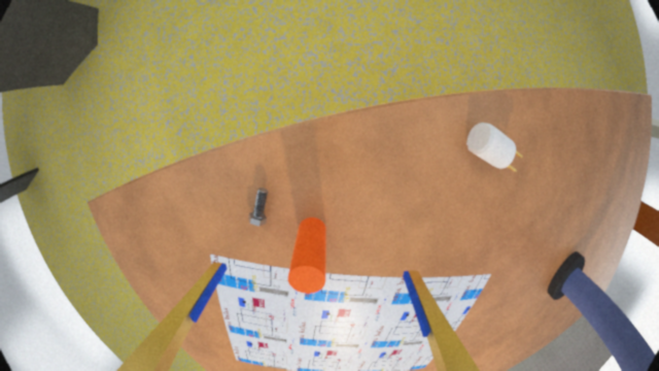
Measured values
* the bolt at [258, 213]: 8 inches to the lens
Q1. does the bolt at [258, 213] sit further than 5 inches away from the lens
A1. Yes.

